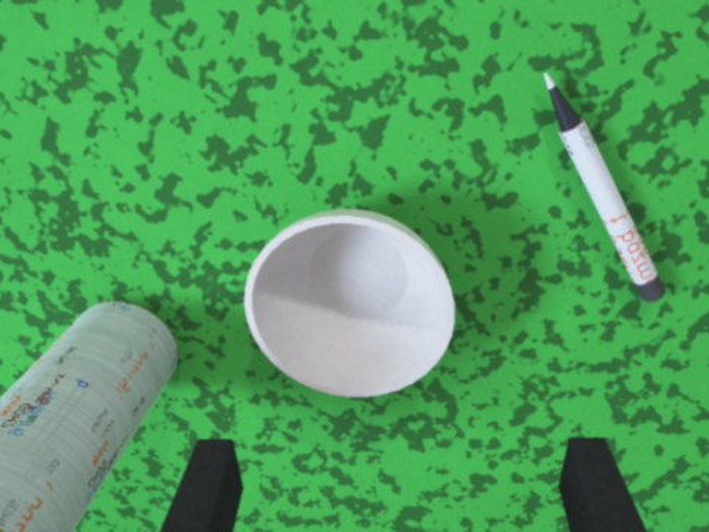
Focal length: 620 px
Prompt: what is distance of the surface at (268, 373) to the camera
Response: roughly 0.327m

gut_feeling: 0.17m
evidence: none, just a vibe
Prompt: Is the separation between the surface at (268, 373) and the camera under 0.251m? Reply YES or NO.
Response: NO

